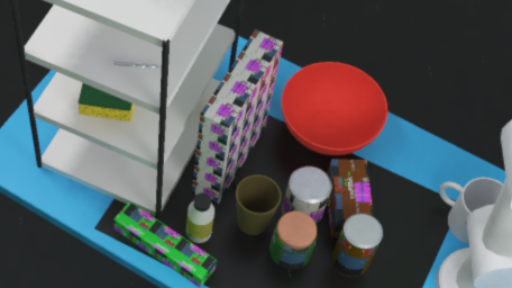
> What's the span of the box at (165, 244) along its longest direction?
0.2m.
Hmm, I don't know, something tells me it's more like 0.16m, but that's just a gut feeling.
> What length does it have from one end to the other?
0.2m end to end.
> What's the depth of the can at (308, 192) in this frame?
The depth is 1.7m.
